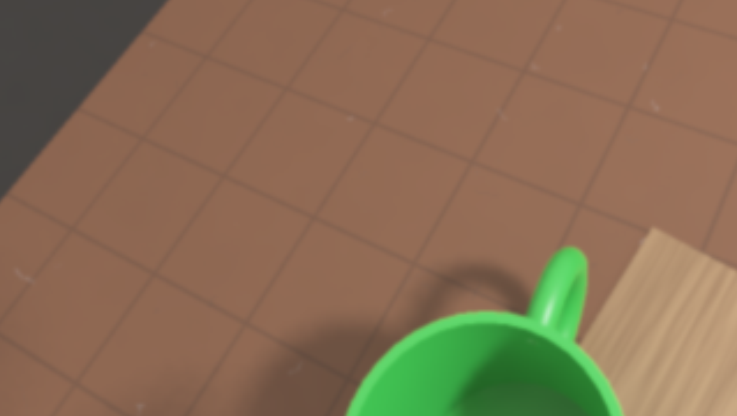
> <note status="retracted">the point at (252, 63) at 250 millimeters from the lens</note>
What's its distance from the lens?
The distance from the camera to the point at (252, 63) is 401 millimeters.
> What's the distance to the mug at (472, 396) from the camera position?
The depth of the mug at (472, 396) is 288 millimeters.
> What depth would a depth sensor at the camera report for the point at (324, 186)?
The point at (324, 186) has a depth from the camera of 355 millimeters.
